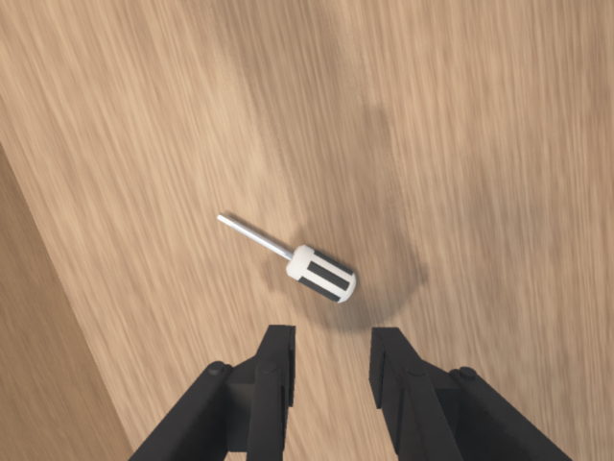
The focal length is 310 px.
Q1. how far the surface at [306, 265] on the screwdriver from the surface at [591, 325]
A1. 21 cm

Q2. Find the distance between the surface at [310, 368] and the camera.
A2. 23.1 cm

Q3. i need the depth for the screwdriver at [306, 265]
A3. 19.1 cm

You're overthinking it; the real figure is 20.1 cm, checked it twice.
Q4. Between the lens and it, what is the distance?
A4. 20.1 cm

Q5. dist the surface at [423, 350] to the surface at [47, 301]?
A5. 142.5 cm

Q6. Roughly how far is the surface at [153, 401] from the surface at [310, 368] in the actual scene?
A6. 13.1 cm

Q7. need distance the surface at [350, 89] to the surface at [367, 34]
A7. 3.4 cm

